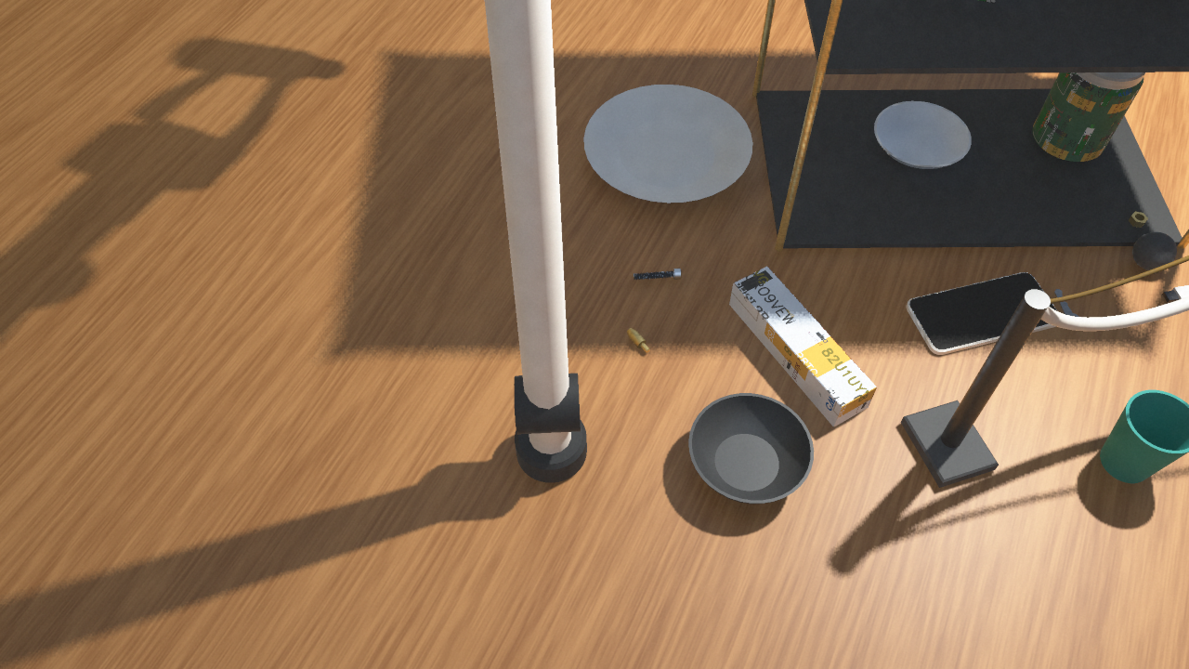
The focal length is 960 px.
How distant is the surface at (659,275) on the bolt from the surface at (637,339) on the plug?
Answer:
~3.6 inches
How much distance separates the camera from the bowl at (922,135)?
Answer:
~46.5 inches
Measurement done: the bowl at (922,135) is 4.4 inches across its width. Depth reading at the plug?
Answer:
~39.5 inches
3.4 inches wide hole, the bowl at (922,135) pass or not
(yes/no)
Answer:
No
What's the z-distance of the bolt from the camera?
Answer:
~41.5 inches
